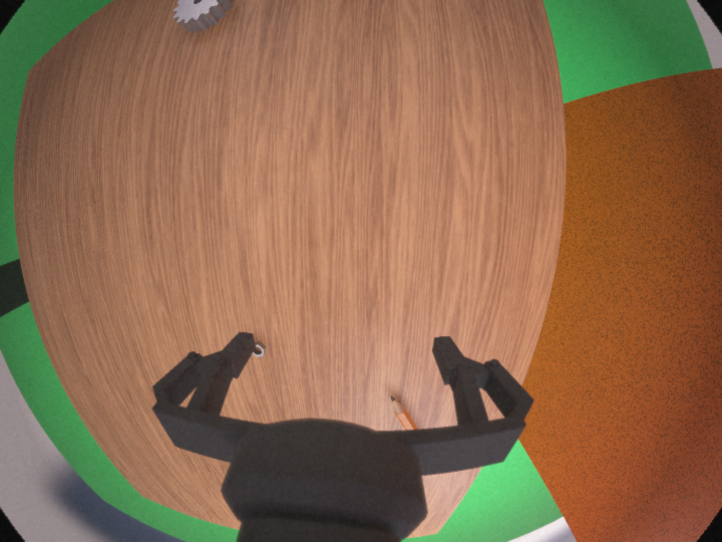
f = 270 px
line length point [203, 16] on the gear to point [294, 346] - 24.6 centimetres.
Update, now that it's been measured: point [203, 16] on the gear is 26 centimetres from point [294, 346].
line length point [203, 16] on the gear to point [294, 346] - 26 centimetres.
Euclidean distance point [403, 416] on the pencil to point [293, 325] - 12 centimetres.
